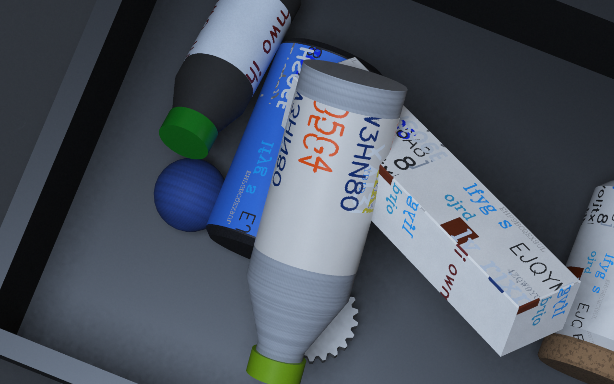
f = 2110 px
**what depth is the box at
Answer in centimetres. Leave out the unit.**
106.5

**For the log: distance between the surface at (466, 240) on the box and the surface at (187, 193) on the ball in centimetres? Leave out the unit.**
20.2

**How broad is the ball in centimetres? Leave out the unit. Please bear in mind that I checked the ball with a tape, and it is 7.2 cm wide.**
7.2

